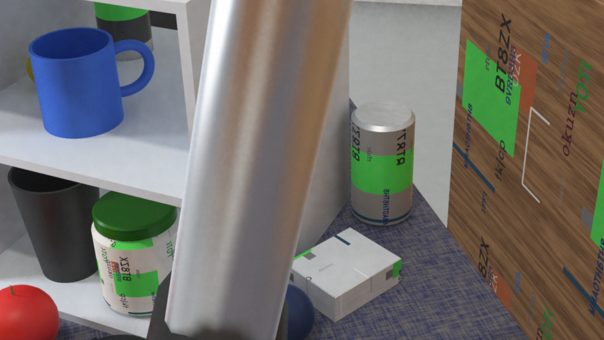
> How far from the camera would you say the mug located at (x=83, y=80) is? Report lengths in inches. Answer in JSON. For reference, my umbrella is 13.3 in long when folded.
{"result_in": 30.4}
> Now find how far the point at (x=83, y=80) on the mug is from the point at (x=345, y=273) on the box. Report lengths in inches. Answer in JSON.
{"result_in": 11.7}
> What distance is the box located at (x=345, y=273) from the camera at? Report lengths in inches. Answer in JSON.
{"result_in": 33.6}
